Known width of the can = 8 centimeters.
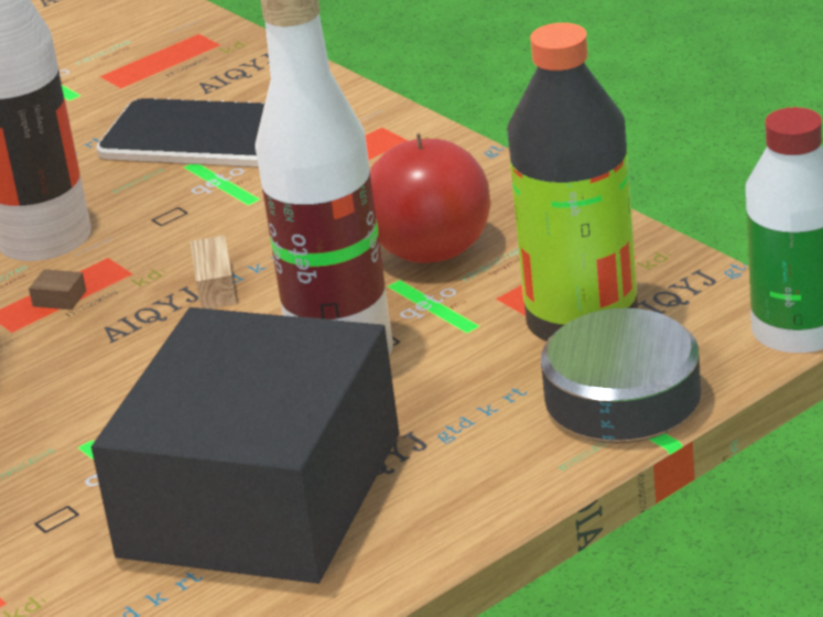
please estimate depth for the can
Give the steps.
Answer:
True size ~ 8.0 cm (given)
Edges: (543, 379), (700, 371)
Size in pixels = sqrt((700 - 543)**2 + (379 - 371)**2) = 157 px
Focal length ~ 2380 px
Distance from the camera = focal length * true size / size in pixels = 2380 * 8.0 / 157 = 121.3 cm
